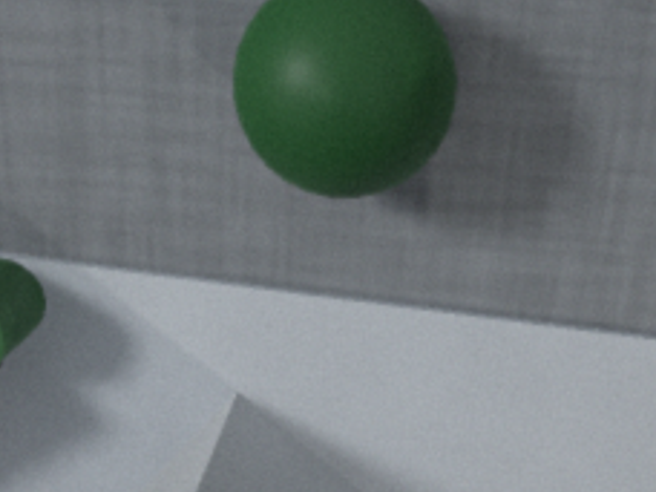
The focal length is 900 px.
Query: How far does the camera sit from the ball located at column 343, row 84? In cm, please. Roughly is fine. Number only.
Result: 15
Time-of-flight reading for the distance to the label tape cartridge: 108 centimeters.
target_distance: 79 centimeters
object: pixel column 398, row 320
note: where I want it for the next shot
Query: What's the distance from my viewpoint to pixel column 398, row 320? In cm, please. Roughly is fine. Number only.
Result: 21
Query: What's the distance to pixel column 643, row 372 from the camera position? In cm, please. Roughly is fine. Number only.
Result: 21
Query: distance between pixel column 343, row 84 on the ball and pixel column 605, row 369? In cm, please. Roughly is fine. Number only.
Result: 10
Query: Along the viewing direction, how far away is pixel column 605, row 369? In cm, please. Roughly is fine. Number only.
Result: 21
